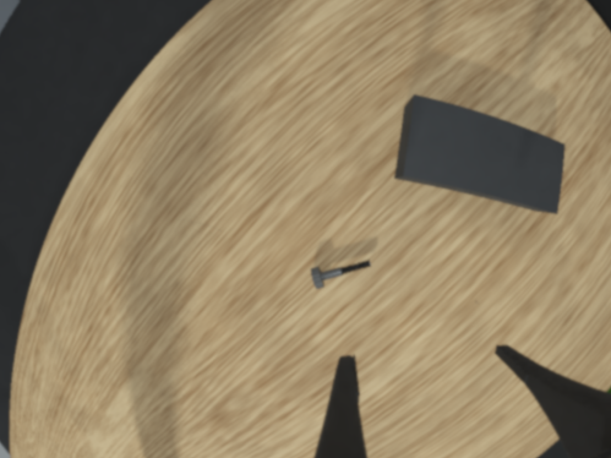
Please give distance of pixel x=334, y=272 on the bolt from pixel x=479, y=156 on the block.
Approx. 4.6 inches.
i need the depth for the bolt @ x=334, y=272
Approx. 7.4 inches.
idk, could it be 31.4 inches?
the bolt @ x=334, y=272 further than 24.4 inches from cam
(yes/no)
No.
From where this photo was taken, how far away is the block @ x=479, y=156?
Approx. 6 inches.
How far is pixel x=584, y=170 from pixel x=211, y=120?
Approx. 11.7 inches.
